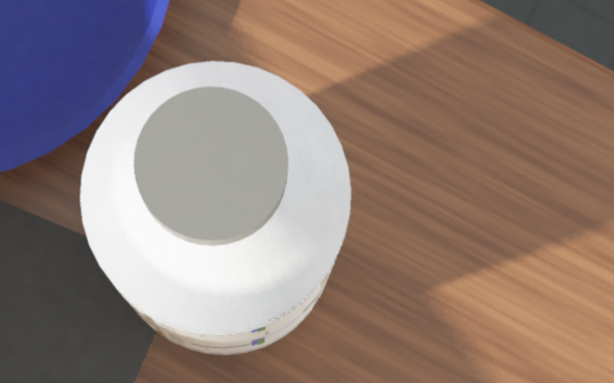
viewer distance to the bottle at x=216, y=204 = 45.8 cm.
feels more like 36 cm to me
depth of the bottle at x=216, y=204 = 45.8 cm.
